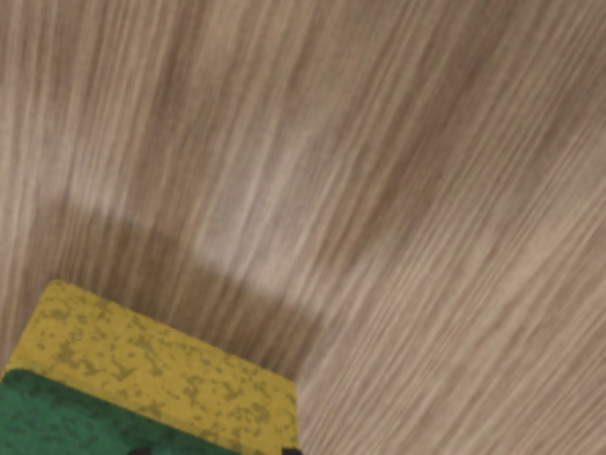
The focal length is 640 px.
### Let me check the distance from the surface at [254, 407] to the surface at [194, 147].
Approximately 6.7 cm.

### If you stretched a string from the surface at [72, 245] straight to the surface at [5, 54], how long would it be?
Approximately 4.7 cm.

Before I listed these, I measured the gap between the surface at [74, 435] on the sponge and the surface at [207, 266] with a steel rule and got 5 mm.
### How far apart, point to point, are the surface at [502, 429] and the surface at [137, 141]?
Approximately 13.6 cm.

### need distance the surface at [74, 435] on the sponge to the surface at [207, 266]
That 5 mm doesn't fit this picture. I'd estimate 5 cm.

